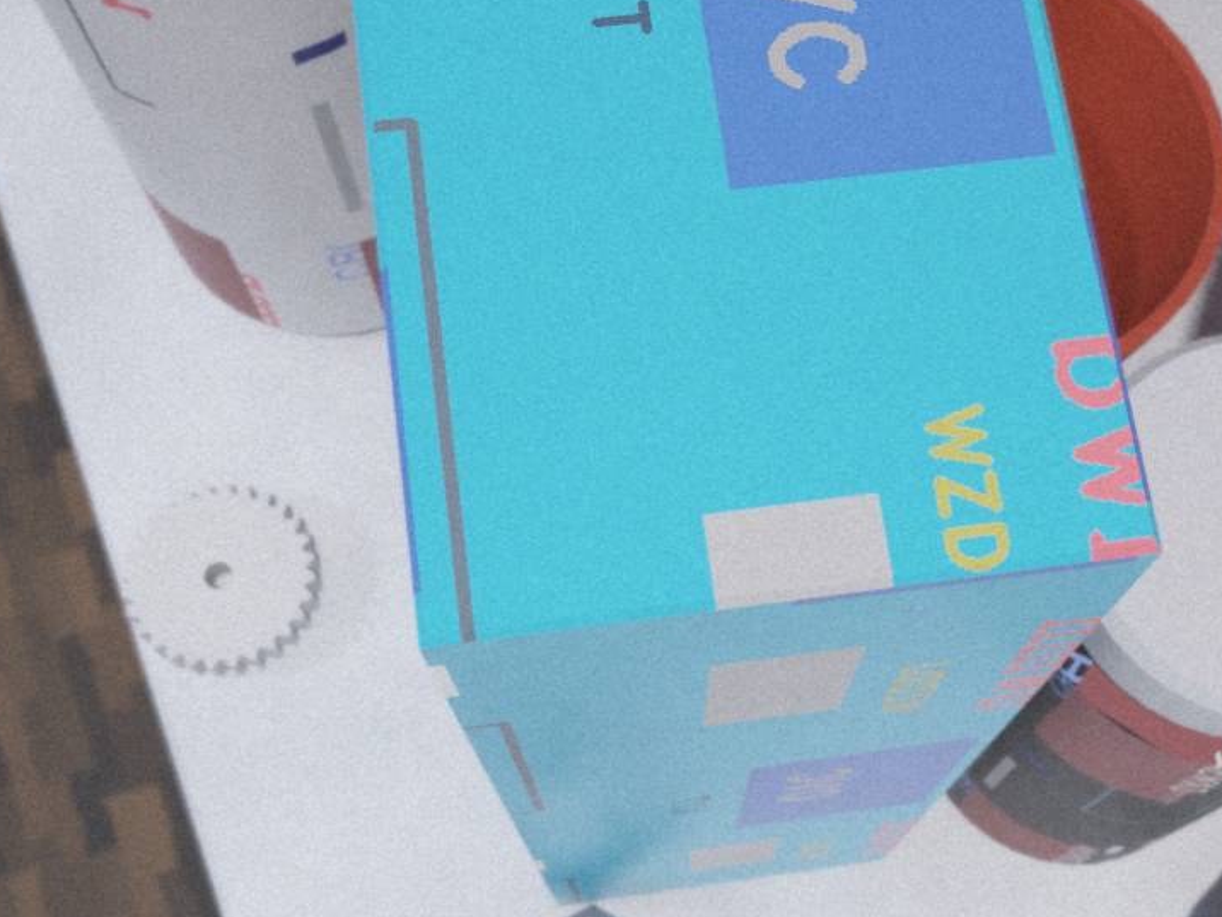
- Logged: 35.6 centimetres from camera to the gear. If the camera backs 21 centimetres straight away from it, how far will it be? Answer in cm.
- 56.6 centimetres
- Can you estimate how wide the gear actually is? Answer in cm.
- 3.8 centimetres
